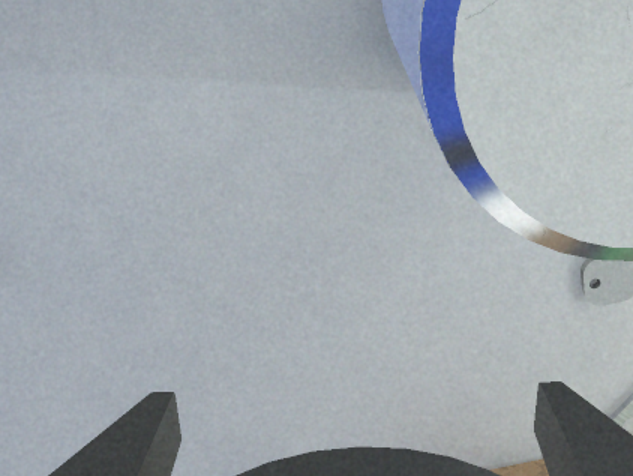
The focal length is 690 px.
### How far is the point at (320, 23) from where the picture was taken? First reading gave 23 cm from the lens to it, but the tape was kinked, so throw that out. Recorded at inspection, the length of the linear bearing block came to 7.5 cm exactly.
Roughly 20.4 cm.

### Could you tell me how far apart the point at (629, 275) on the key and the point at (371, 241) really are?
Roughly 9.1 cm.

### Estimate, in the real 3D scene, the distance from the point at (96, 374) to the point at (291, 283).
Roughly 8.1 cm.

